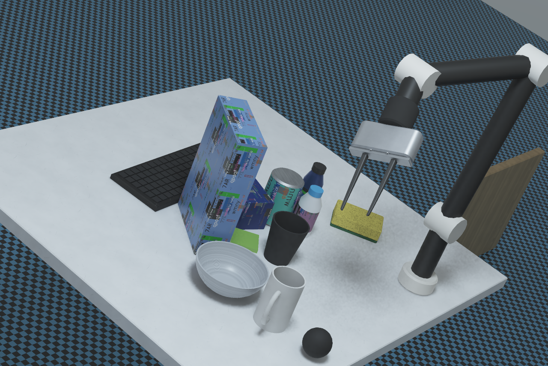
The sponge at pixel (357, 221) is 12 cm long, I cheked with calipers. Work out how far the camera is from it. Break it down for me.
Real size = 12.0 cm (as stated)
Edge pixels: (332, 211), (381, 230)
Size in the image = √((381 − 332)² + (230 − 211)²) = 53 px
Focal length ≈ 1340 px
Depth = focal length × real size / size in the image = 1340 × 12.0 / 53 = 303.4 cm
